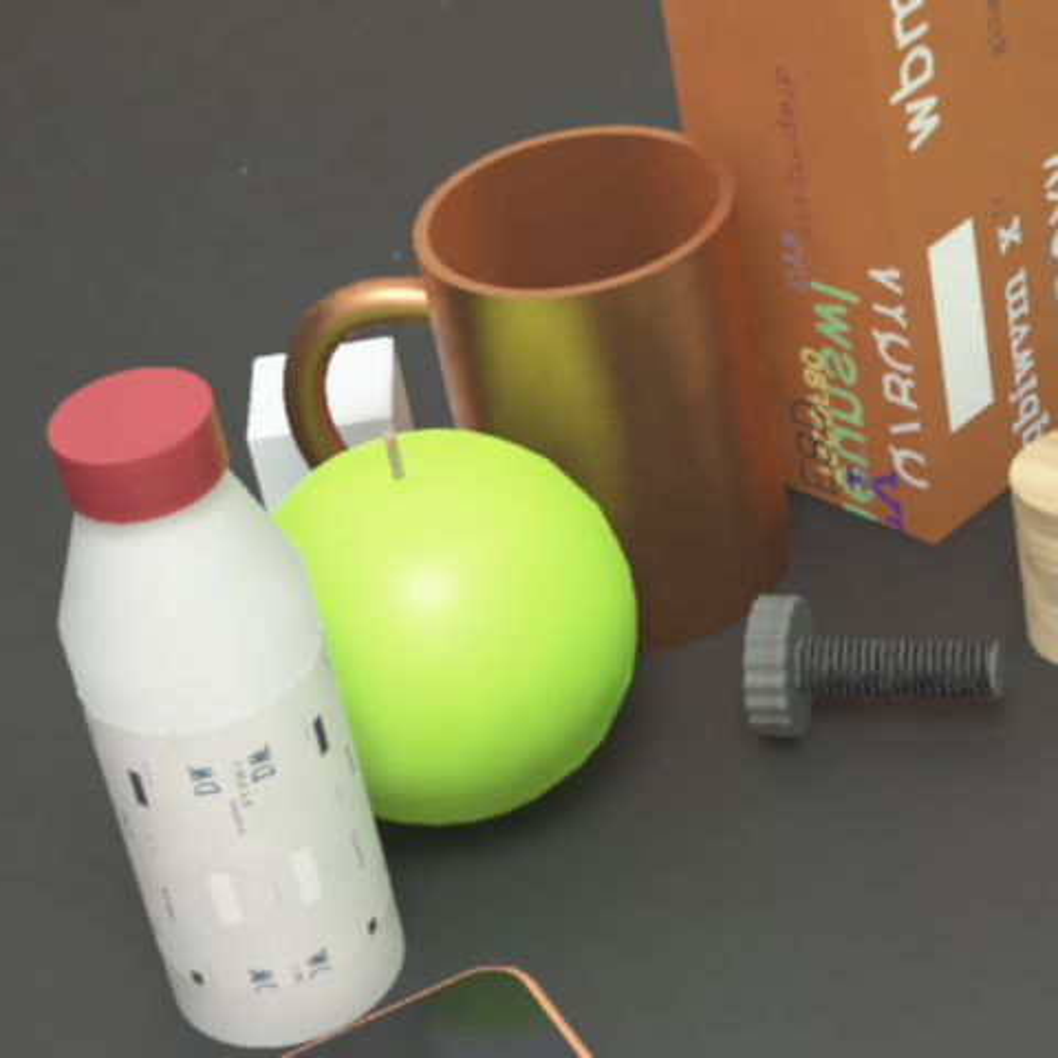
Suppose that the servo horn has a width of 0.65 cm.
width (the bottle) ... 5 cm
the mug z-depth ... 70 cm
